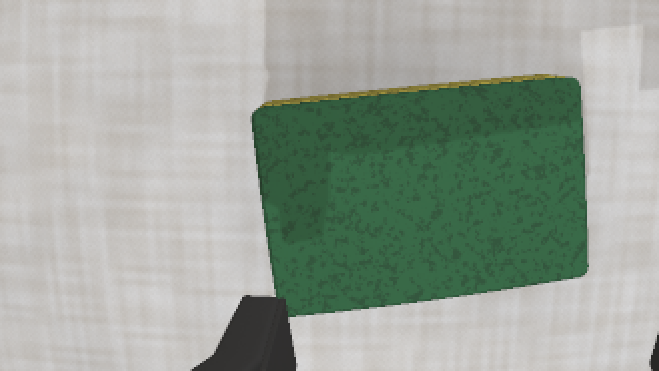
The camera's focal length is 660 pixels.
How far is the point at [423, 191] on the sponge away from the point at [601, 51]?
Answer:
Roughly 75 millimetres in a straight line.
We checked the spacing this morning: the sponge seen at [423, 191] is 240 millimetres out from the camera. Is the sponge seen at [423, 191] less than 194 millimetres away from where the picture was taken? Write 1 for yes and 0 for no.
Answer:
0
